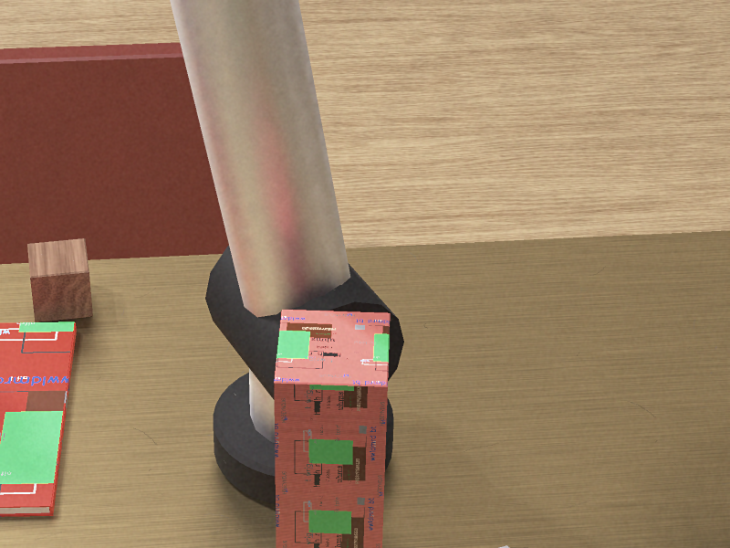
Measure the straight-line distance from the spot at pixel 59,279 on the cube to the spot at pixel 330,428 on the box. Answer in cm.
40.2 centimetres.
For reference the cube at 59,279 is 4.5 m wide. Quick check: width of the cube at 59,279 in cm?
4.5 m can't be right. It looks like about 4.5 centimetres.
